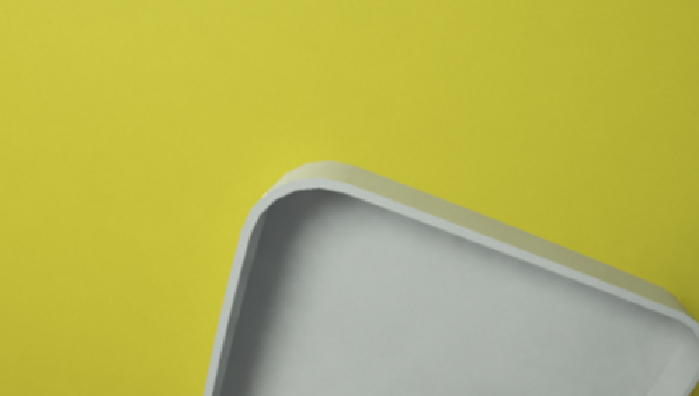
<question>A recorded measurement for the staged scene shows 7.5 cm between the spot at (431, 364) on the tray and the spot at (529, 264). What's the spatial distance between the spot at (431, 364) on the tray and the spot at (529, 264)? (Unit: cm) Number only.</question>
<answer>7.5</answer>
